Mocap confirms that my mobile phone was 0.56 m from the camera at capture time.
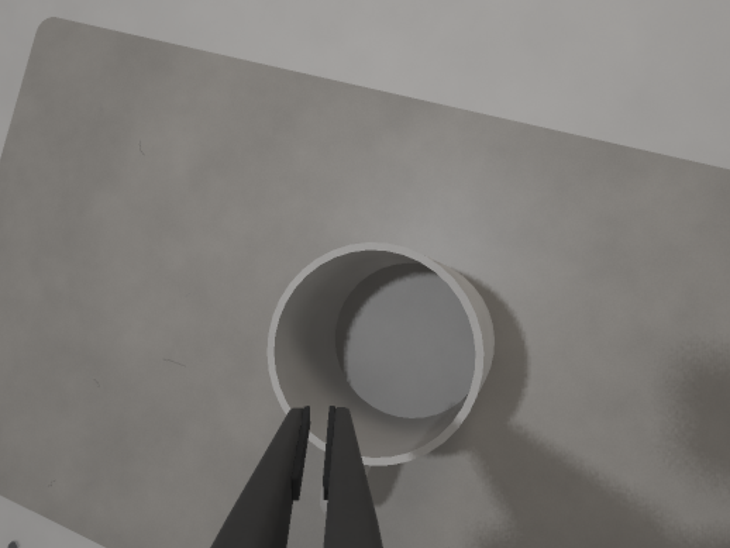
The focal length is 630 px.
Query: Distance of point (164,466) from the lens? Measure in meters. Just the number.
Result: 0.361
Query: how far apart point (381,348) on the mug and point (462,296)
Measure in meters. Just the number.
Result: 0.102
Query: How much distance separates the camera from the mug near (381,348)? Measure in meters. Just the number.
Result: 0.33
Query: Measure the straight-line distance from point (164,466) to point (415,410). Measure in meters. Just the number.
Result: 0.151
